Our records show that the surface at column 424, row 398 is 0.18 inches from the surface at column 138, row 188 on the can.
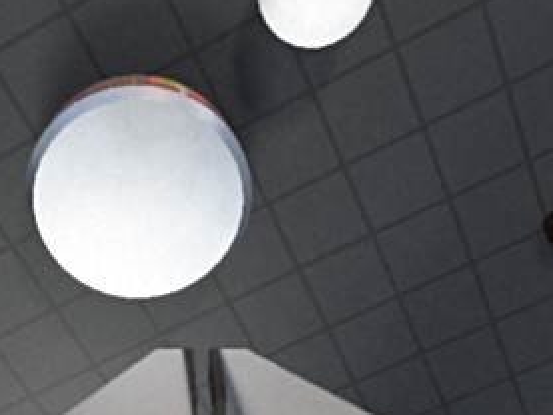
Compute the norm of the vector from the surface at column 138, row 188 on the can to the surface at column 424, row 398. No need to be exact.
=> It looks closer to 8 inches, so I'd double-check that 0.18 inches.
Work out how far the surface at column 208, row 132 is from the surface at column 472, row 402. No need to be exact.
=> 8 inches
